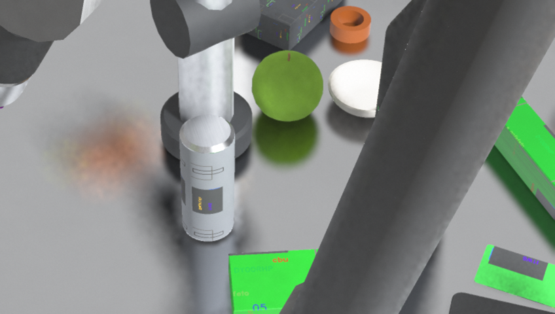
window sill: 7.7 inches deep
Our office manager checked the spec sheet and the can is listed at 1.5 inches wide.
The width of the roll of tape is 1.4 inches.
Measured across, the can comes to 1.5 inches.
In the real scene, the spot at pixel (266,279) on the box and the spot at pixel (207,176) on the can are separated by 3.3 inches, point to point.
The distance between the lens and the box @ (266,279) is 32.9 inches.
